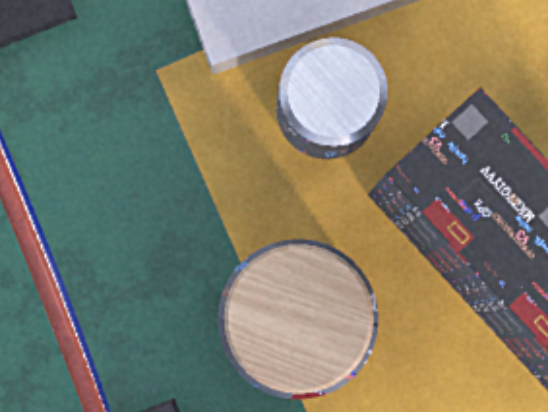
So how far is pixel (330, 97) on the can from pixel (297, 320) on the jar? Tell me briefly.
The distance is about 0.11 m.
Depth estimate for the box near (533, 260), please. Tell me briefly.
Estimated at 1.64 m.
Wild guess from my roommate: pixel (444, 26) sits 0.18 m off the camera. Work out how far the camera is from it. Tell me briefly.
Somewhere near 1.87 m.
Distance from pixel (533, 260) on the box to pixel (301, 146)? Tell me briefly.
That's roughly 0.21 m.
